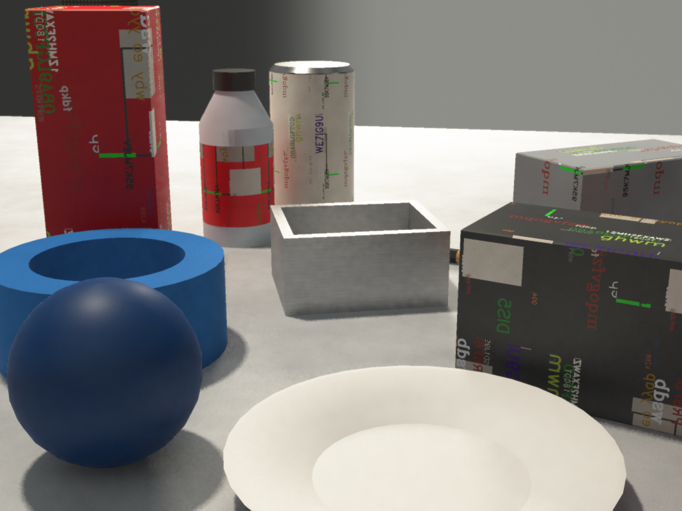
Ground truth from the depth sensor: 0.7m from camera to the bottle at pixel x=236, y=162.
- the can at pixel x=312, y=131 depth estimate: 0.758m
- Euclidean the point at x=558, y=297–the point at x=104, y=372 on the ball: 0.213m
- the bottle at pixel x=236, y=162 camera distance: 0.7m
